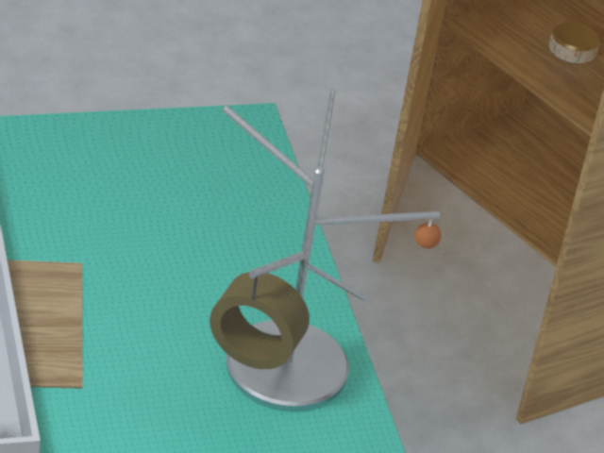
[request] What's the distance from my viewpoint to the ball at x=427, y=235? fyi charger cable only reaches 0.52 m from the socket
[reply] 2.4 m
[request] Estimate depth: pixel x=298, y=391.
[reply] 2.46 m
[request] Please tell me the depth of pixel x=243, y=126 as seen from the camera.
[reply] 2.32 m
